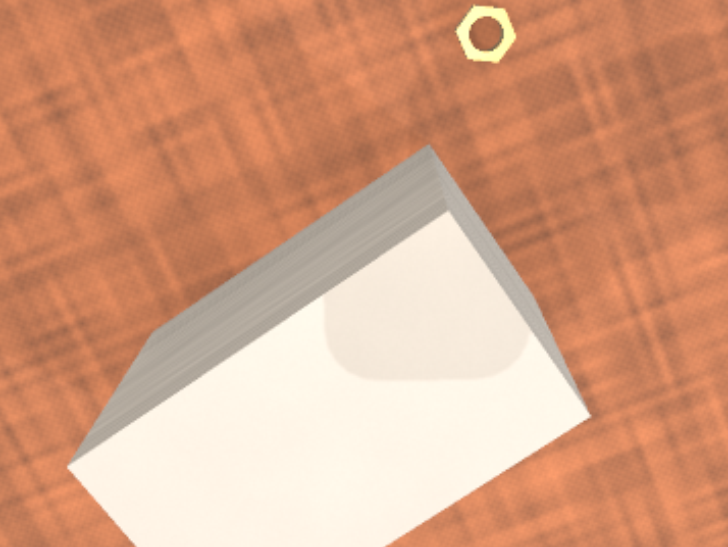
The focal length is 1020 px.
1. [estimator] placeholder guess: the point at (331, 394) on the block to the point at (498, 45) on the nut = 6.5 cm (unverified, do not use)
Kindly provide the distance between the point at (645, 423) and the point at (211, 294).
Close to 12.4 cm.
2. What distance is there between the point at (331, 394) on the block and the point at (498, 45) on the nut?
Close to 10.1 cm.
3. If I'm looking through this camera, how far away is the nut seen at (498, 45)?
About 24.6 cm.
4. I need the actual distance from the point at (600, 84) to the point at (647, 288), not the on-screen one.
approx 5.6 cm
